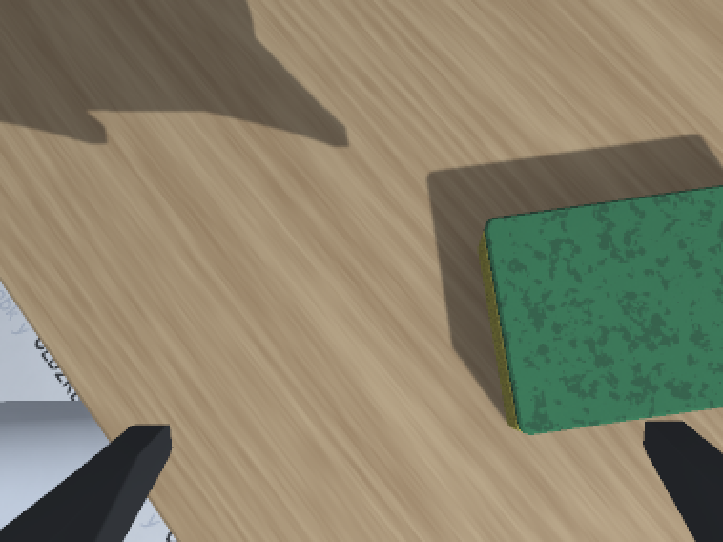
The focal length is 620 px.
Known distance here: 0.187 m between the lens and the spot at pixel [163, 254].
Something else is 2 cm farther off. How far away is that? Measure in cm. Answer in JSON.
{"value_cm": 20.7}

